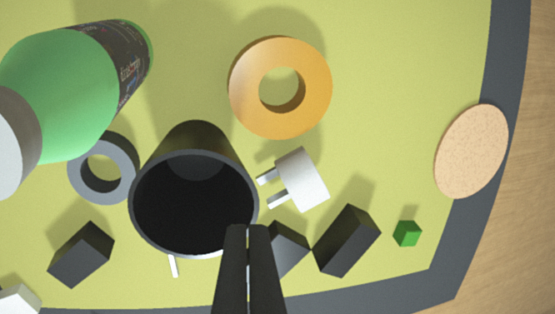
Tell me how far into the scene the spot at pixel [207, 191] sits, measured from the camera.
234 millimetres
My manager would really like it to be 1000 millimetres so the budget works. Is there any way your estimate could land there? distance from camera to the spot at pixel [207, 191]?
234 millimetres
